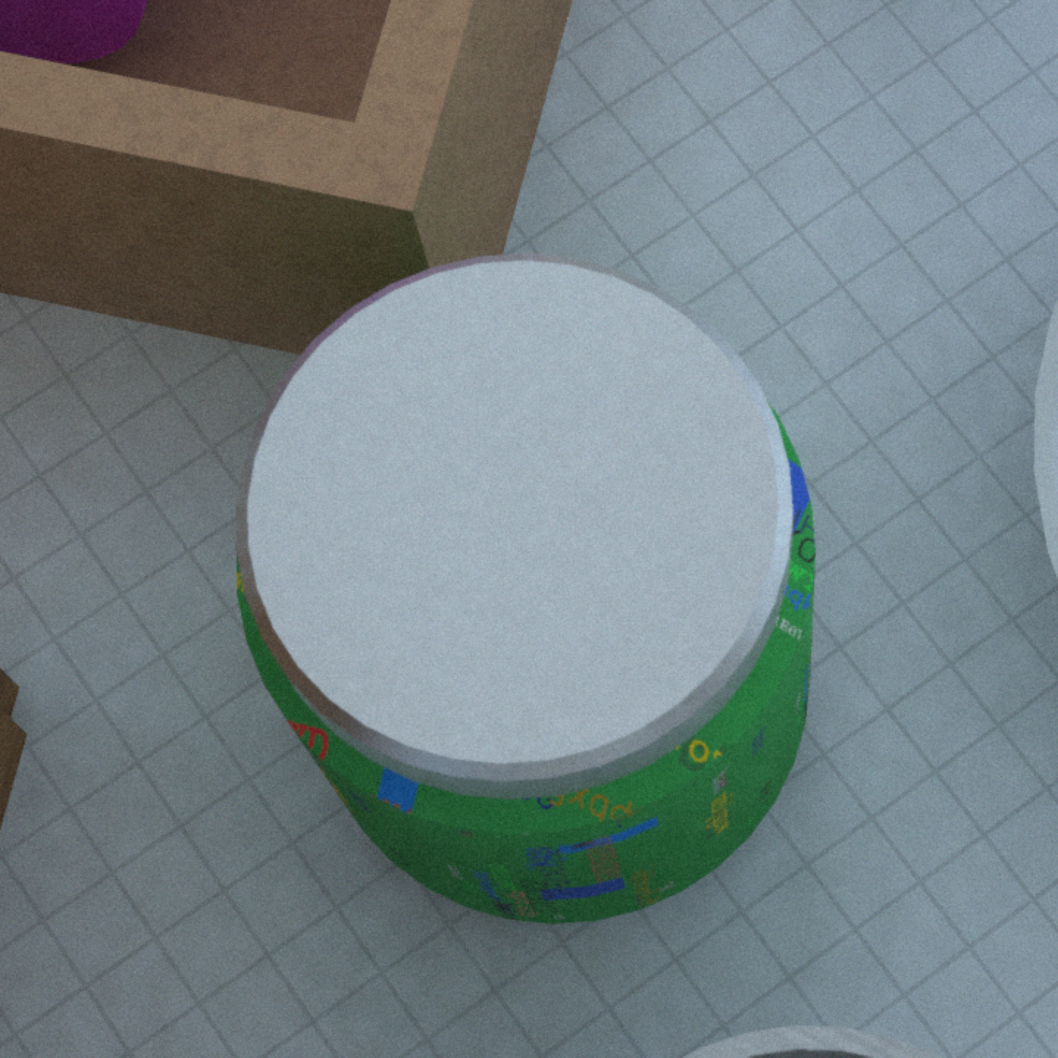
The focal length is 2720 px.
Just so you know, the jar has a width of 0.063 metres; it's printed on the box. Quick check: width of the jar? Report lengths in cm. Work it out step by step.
Real size = 6.3 cm, as given
So the width is 6.3 cm.
